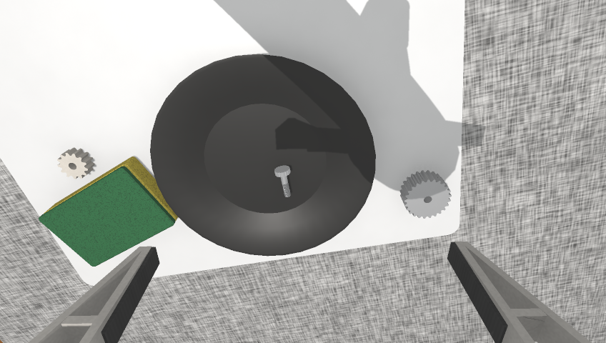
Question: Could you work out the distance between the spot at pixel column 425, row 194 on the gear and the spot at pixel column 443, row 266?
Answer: That's roughly 12 centimetres.

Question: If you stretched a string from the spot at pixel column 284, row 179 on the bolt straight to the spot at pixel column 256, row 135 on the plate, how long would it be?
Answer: I get 5 centimetres.

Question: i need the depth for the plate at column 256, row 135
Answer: About 31 centimetres.

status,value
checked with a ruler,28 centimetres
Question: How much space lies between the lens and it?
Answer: The answer is 28 centimetres.

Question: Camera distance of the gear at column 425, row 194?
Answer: Depth: 29 centimetres.

